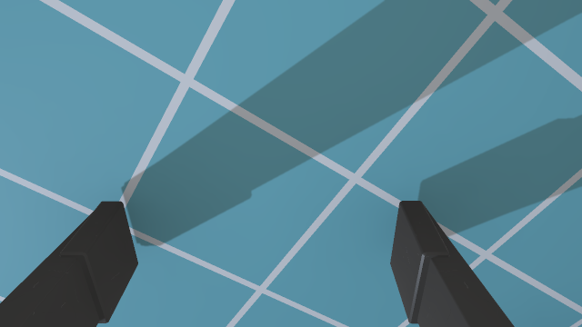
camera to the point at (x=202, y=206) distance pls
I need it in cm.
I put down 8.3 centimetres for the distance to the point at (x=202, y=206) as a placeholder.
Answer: Depth: 12.1 centimeters.
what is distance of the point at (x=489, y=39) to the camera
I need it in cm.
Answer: The point at (x=489, y=39) sits about 9.7 centimeters away.
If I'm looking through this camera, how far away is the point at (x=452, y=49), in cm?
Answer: Close to 9.8 centimeters.
